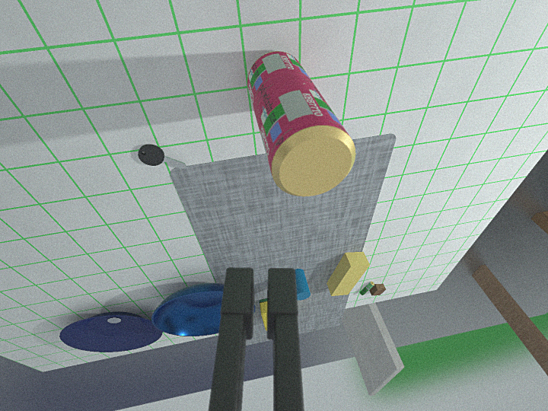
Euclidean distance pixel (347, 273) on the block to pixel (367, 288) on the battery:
15cm
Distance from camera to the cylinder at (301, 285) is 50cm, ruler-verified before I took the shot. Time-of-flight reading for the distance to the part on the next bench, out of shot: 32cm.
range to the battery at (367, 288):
63cm
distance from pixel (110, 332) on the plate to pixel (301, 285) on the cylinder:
40cm
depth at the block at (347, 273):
51cm
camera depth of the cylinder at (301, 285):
50cm
